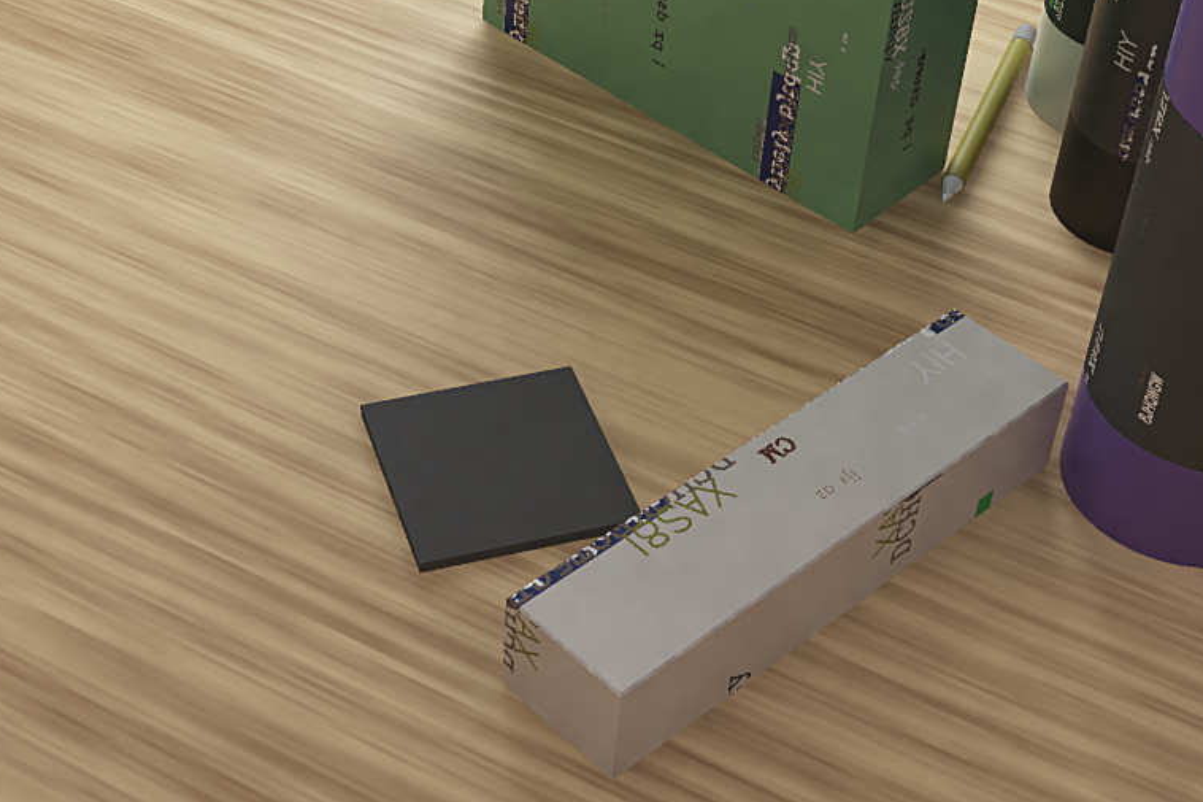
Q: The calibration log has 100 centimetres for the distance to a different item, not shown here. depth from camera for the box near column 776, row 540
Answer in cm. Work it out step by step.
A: Physical size: about 5.7 cm
Edge pixels: (729, 455), (843, 612)
Size in the image = sqrt((843 - 729)^2 + (612 - 455)^2) = 194 px
Focal length: about 2300 px
Distance from the camera = focal length * physical size / size in the image = 2300 * 5.7 / 194 = 67.6 cm
